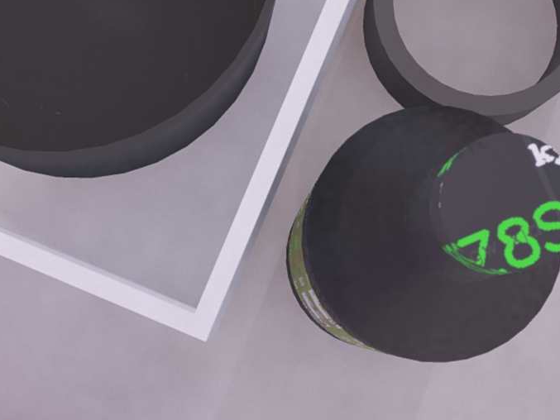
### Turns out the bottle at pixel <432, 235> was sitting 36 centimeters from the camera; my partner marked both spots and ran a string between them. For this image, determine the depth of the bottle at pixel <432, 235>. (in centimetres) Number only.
36

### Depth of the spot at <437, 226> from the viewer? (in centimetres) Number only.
34.3

